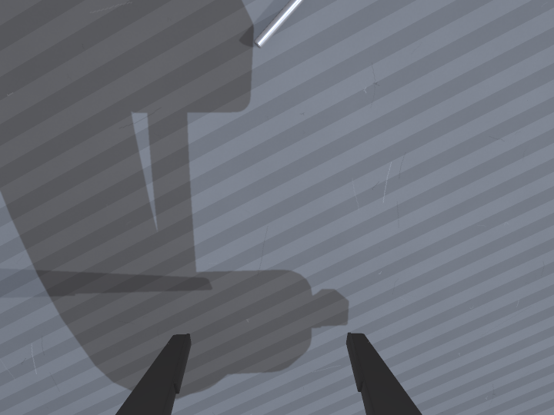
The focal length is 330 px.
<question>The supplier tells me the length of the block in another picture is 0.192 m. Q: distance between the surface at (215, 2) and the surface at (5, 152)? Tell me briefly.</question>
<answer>~0.105 m</answer>
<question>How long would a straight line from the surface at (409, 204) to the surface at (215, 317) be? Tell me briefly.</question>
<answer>About 0.111 m, straight-line.</answer>
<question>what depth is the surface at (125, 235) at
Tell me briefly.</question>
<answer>The depth is 0.152 m.</answer>
